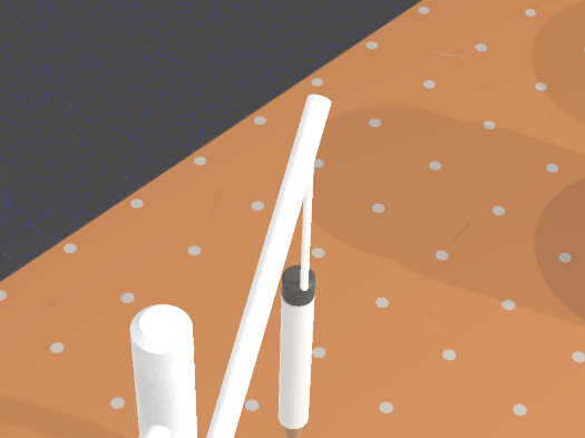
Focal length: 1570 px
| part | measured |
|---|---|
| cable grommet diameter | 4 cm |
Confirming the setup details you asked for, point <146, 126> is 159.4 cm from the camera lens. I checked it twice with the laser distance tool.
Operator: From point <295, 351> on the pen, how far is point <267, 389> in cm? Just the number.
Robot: 9.8
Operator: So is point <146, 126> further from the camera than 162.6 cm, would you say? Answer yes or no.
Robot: no
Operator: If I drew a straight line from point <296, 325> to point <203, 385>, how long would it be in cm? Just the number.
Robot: 11.4
